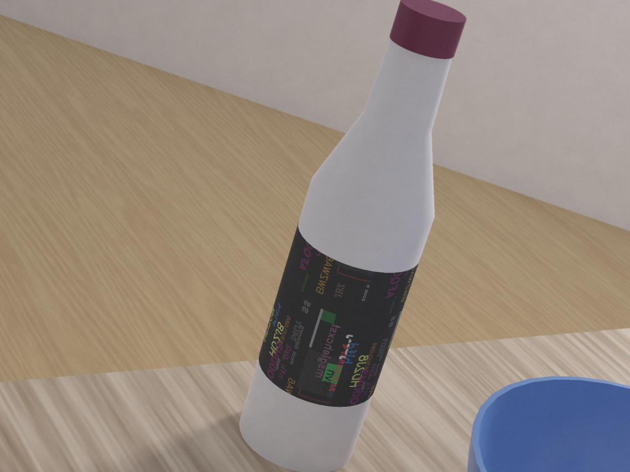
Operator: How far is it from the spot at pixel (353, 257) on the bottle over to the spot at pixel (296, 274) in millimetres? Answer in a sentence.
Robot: Measured point to point, the spot at pixel (353, 257) on the bottle and the spot at pixel (296, 274) are 34 mm apart.
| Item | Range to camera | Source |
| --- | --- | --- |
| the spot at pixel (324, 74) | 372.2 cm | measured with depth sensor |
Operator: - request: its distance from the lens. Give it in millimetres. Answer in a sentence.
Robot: The distance between the lens and the spot at pixel (324, 74) is 3722 mm.
